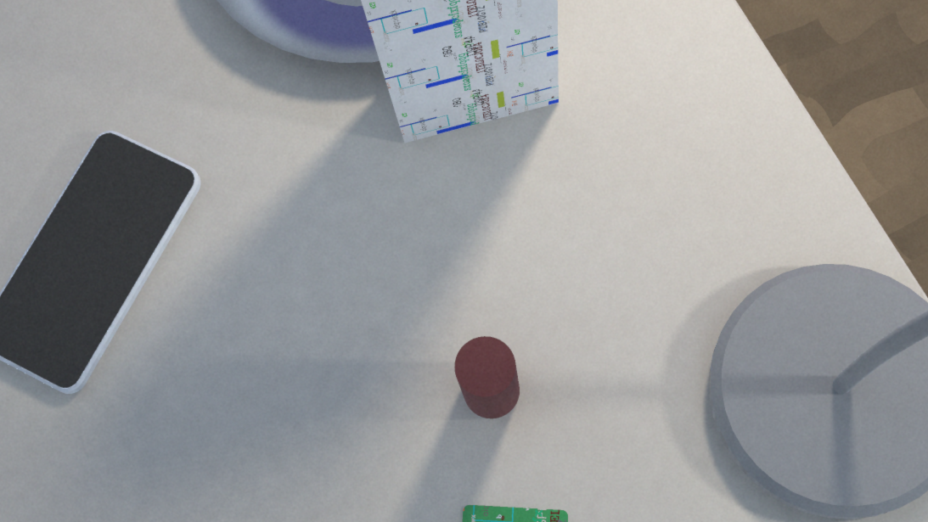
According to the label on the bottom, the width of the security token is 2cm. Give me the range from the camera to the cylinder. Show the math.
Real size ≈ 2.8 cm
Edge pixels: (458, 382), (516, 372)
Apparent size = √((516 - 458)² + (382 - 372)²) = 59 px
Focal length ≈ 1370 px
Depth = focal length · real size / apparent size = 1370 · 2.8 / 59 = 65.0 cm
